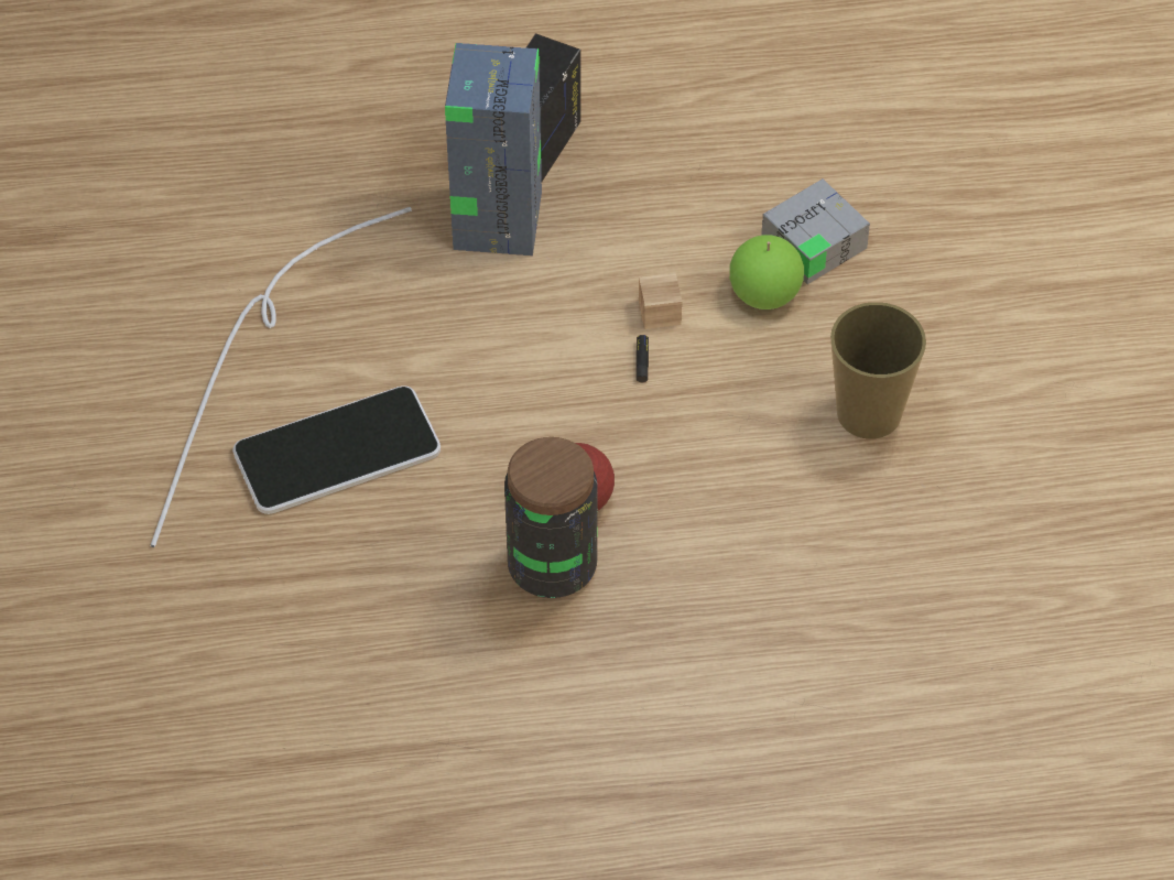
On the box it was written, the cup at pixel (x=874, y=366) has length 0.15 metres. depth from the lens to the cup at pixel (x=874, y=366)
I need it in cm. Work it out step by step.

Actual size ≈ 15.0 cm (as stated)
Edge pixels: (847, 430), (890, 304)
Size in the image = √((890 - 847)² + (430 - 304)²) = 133 px
Focal length ≈ 2990 px
Depth = focal length × actual size / size in the image = 2990 × 15.0 / 133 = 337.2 cm
